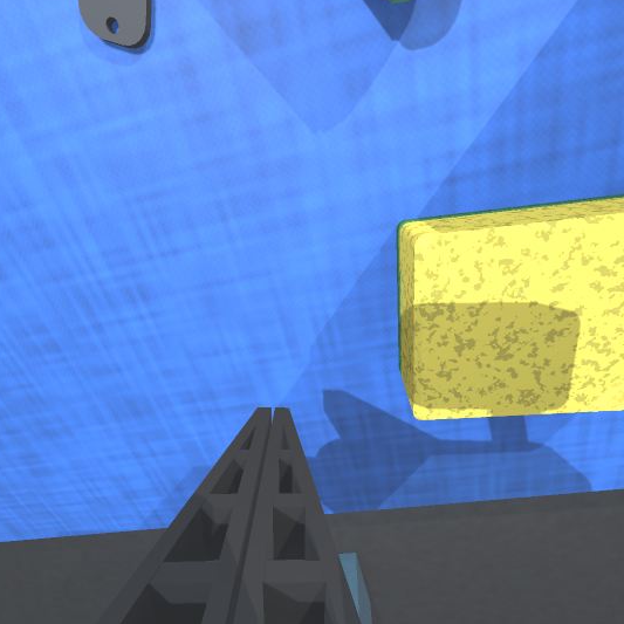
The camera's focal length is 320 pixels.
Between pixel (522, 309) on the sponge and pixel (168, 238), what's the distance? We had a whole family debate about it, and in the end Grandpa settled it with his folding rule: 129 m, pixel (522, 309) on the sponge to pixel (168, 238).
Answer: I think there's been a mix-up: it looks like 129 mm, not 129 m.
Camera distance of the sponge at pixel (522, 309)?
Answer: Roughly 94 mm
